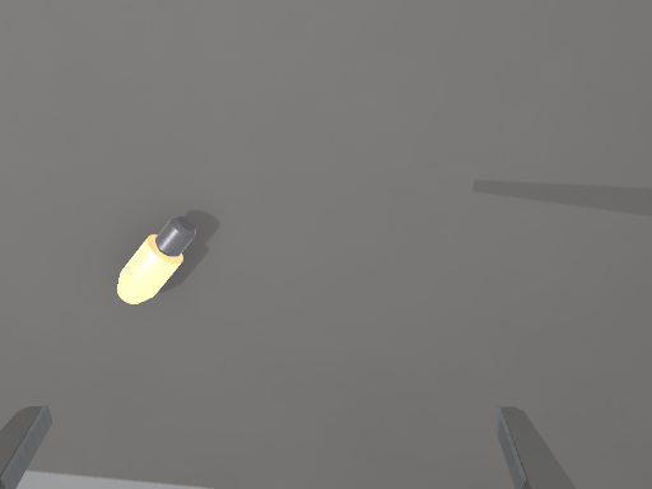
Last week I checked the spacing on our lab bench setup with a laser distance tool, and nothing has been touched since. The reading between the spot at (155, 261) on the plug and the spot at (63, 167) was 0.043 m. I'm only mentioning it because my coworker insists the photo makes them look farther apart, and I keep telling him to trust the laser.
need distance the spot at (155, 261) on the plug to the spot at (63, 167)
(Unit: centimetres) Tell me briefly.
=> 4.3 cm
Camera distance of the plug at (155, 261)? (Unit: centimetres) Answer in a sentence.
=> That's 19.5 cm.
